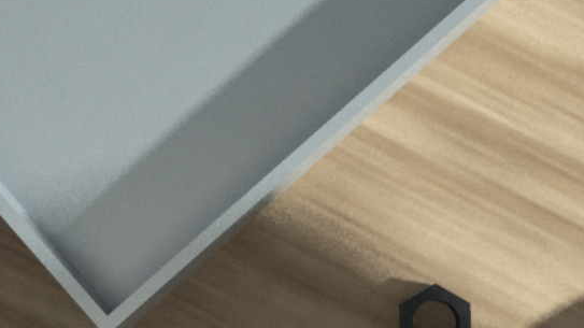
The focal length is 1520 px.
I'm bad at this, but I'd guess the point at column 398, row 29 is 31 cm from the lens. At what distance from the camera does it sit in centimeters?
36.5 cm.
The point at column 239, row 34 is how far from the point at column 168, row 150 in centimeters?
3.3 cm.
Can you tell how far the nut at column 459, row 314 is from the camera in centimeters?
35.2 cm.
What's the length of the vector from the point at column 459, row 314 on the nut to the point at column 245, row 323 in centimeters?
5.1 cm.
